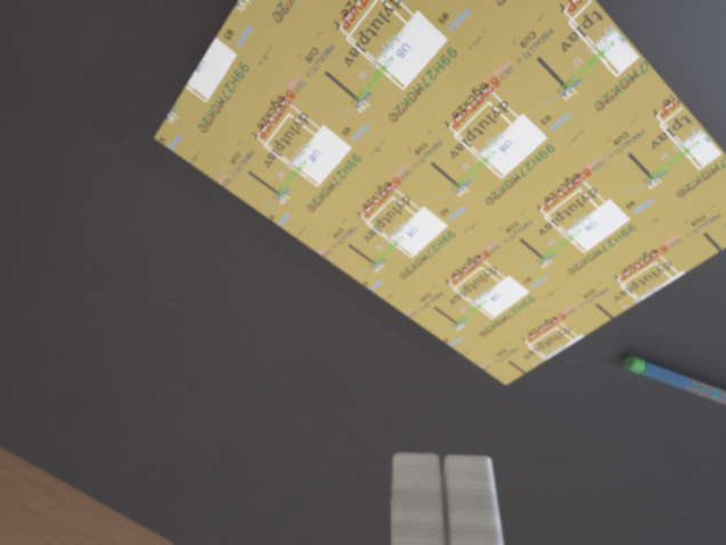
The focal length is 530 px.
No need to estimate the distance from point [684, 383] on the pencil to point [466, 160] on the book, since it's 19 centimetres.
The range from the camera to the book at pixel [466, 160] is 20.5 centimetres.
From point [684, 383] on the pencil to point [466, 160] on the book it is 19 centimetres.
